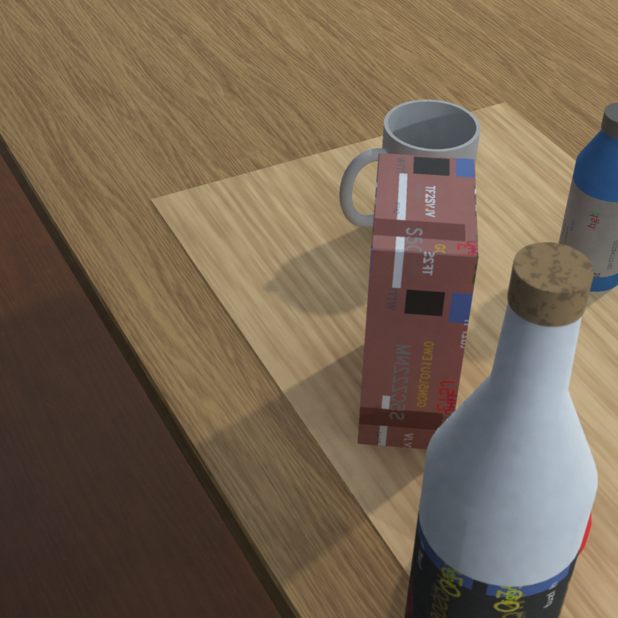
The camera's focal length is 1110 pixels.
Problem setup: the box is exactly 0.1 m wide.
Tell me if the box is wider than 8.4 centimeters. yes
